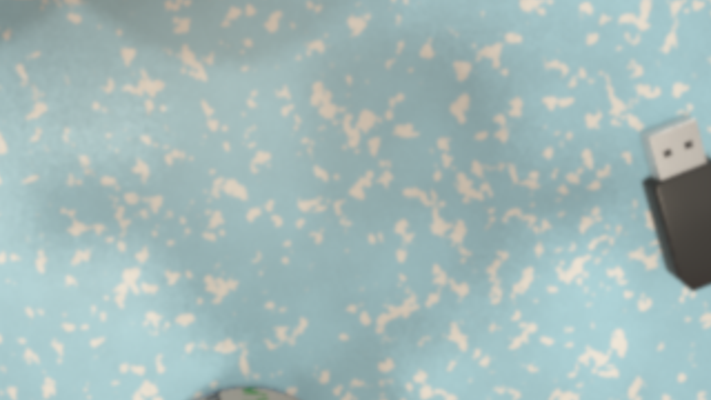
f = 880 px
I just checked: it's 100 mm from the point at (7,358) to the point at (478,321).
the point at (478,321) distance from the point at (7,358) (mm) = 100
